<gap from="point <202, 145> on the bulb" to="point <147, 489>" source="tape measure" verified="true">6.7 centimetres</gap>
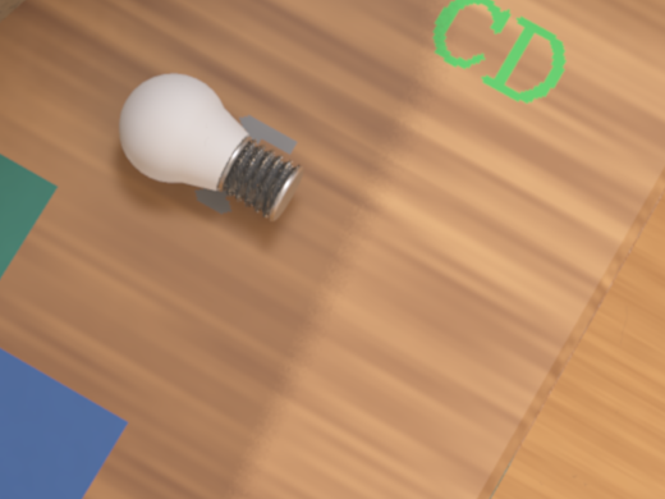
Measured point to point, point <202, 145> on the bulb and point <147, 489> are 6.7 centimetres apart.
